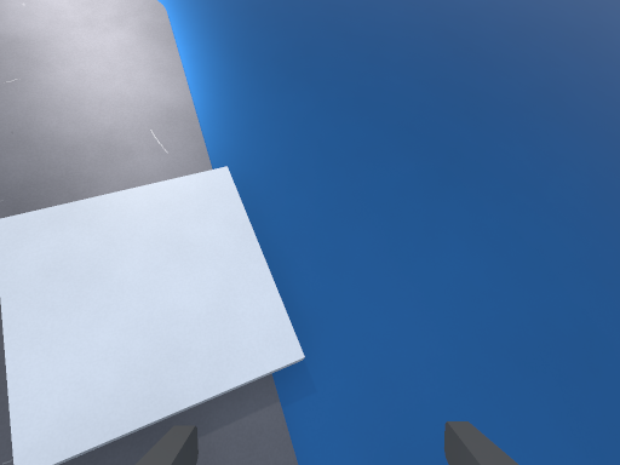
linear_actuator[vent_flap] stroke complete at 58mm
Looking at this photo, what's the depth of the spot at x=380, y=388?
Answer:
129mm.
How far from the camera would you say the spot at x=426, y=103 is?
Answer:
205mm.
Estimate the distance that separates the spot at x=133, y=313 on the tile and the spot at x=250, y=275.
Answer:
39mm.
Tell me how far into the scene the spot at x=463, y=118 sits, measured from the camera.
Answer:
204mm.
